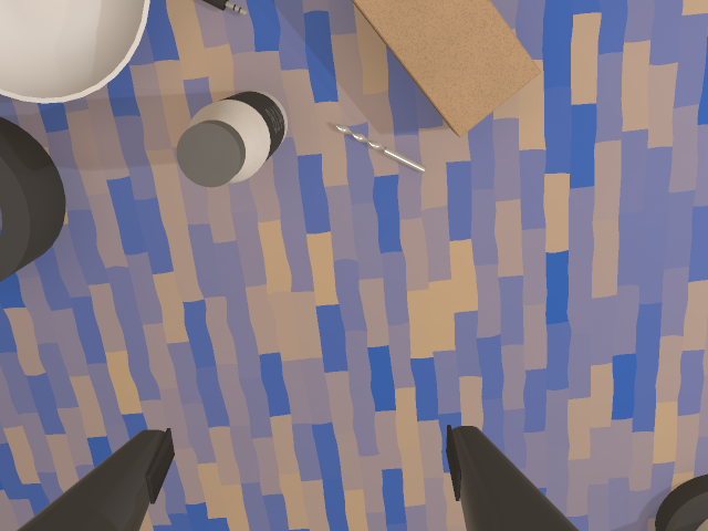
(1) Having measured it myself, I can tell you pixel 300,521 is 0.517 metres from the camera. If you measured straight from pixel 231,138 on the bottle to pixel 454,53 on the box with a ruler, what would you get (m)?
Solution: 0.143 metres
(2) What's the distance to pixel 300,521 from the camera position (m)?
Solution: 0.517 metres
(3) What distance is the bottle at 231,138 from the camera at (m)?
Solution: 0.285 metres
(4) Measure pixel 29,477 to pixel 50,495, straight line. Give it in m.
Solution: 0.023 metres
